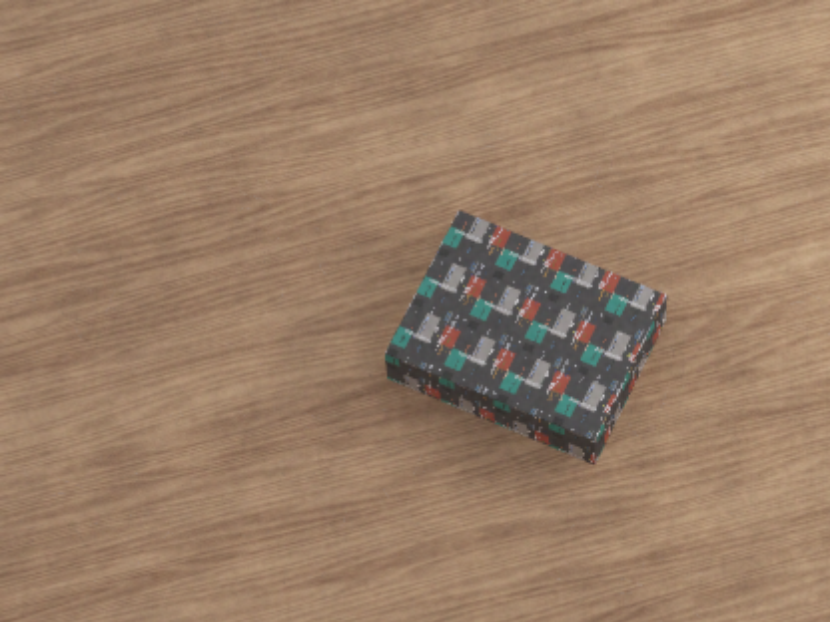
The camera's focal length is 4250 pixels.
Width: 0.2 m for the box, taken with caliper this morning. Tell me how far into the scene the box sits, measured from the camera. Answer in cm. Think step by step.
Actual size: about 20.0 cm (as stated)
Opposite edges: (417, 291), (635, 382)
Size in pixels = sqrt((635 - 417)^2 + (382 - 291)^2) = 236 px
Distance = focal length * actual size / size in pixels = 4250 * 20.0 / 236 = 360.2 cm
